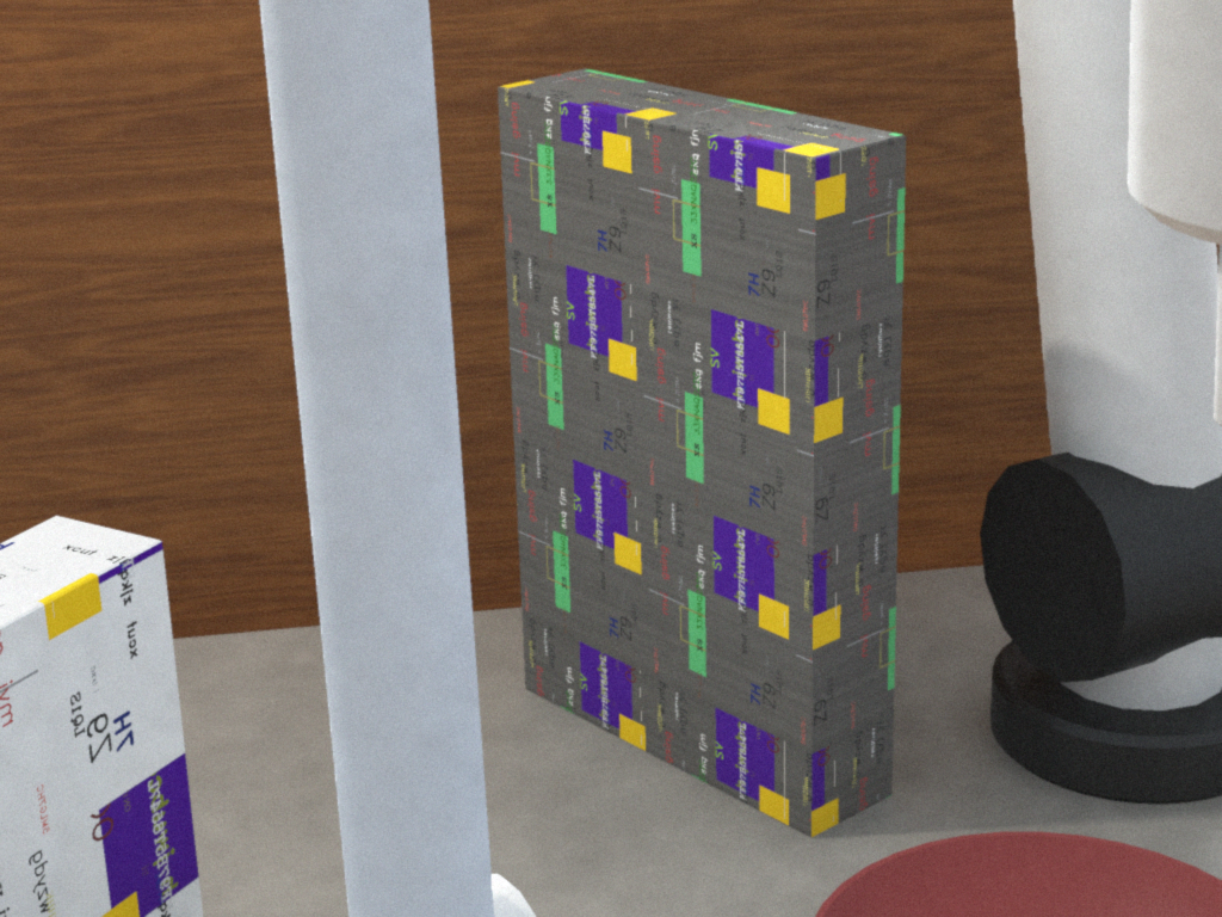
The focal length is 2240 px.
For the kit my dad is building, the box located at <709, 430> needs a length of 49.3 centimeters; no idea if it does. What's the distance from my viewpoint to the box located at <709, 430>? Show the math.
Real size ~ 31.6 cm
Endpoints: (688, 772), (702, 93)
Size in the image = sqrt((702 - 688)**2 + (772 - 93)**2) = 679 px
Depth = focal length * real size / size in the image = 2240 * 31.6 / 679 = 104.2 cm
